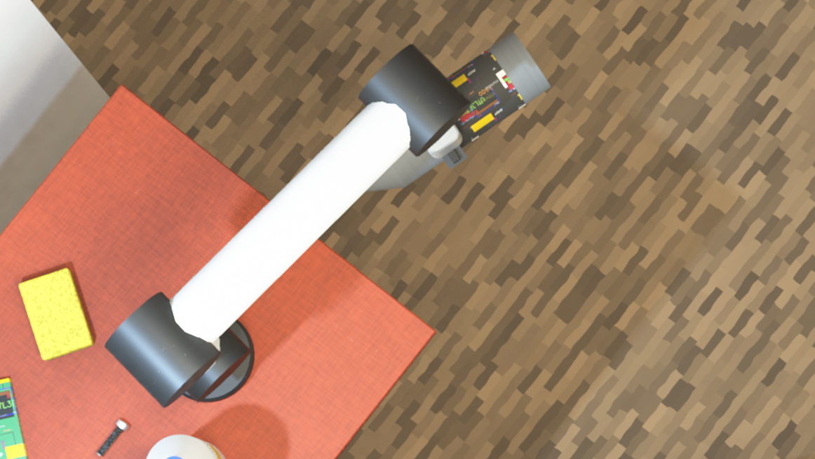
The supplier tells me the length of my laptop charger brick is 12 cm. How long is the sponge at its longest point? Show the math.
Distance ~ 416.6 cm
Edges: (44, 276), (69, 353)
Apparent span = sqrt((69 - 44)**2 + (353 - 276)**2) = 81 px
Focal length ~ 3140 px
Physical span = distance * apparent span / focal length = 416.6 * 81 / 3140 = 10.7 cm
